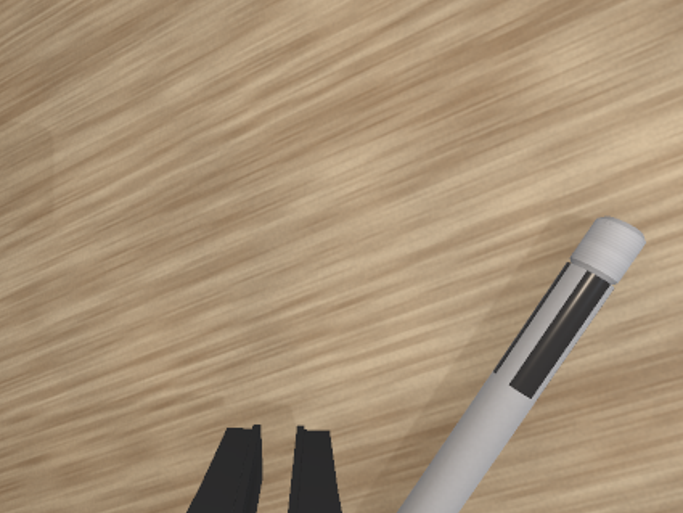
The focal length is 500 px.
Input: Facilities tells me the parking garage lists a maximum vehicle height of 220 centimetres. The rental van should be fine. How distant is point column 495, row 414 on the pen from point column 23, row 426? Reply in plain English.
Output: From point column 495, row 414 on the pen to point column 23, row 426 it is 11.5 centimetres.
